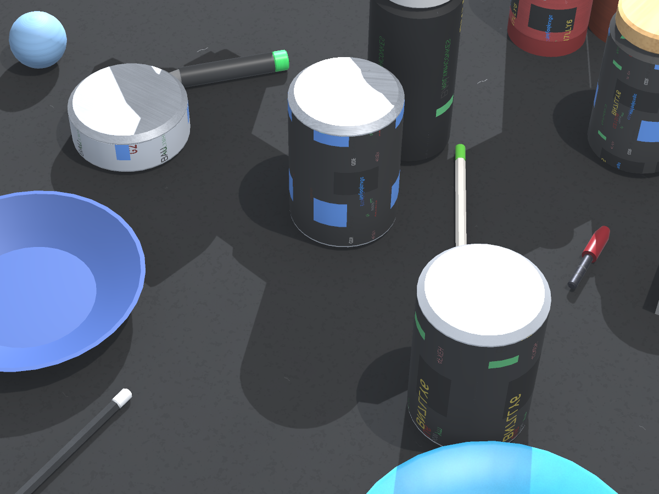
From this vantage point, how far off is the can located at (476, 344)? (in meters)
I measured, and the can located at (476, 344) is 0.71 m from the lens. 0.71 m
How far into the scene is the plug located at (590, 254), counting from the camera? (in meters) Approx. 0.88 m
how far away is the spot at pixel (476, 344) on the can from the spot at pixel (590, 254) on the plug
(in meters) Approx. 0.2 m
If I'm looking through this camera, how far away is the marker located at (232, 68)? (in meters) Approx. 1 m
